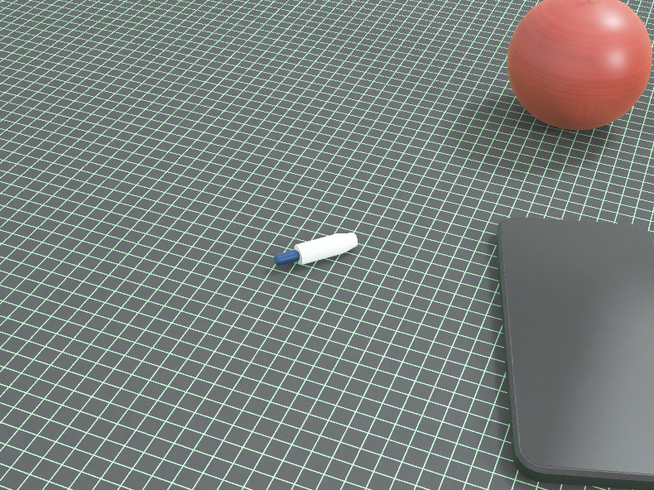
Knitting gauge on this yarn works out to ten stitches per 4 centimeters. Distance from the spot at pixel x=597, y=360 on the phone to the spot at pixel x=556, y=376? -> around 2 centimeters
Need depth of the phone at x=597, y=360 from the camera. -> around 38.9 centimeters
